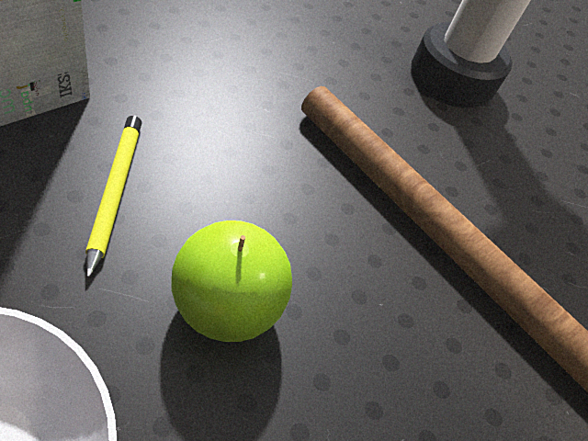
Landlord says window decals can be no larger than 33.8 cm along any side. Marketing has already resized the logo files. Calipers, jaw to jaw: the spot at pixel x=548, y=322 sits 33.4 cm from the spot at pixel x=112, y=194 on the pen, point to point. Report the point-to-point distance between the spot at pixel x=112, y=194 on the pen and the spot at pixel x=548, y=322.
33.4 cm.

